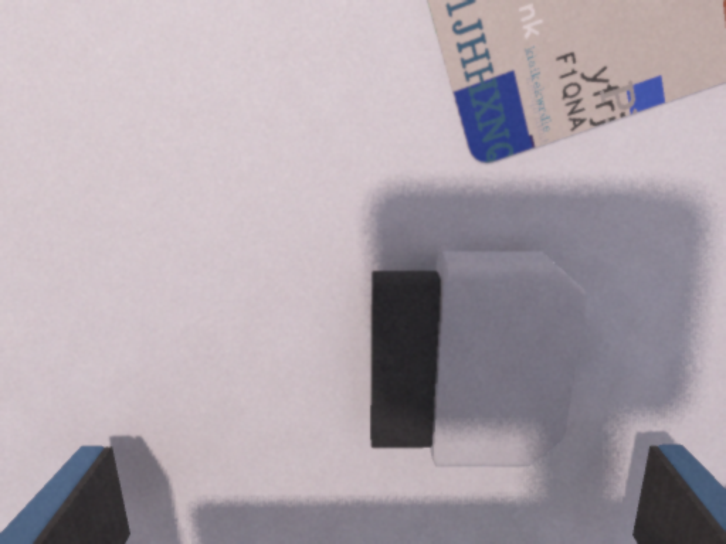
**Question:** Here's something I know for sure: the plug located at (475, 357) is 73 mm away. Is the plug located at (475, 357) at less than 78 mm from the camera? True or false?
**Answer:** True

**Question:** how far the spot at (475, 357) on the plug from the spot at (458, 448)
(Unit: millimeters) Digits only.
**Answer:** 15

